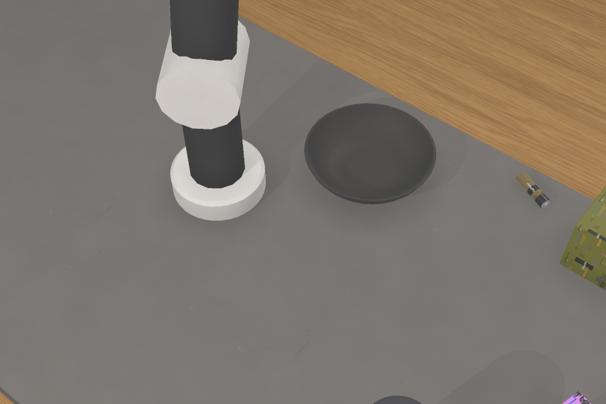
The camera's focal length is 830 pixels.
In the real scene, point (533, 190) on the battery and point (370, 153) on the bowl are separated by 20cm, point to point.
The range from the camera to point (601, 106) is 211cm.
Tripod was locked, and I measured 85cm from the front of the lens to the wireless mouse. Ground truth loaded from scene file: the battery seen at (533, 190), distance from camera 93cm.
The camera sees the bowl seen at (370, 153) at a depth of 98cm.
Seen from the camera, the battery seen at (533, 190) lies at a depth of 93cm.
